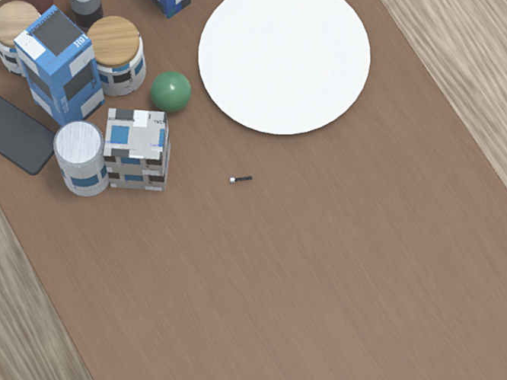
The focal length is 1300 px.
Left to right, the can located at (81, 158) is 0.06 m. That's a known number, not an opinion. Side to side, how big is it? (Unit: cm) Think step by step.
Actual size = 6.0 cm (from the question)
Answer: 6.0 cm
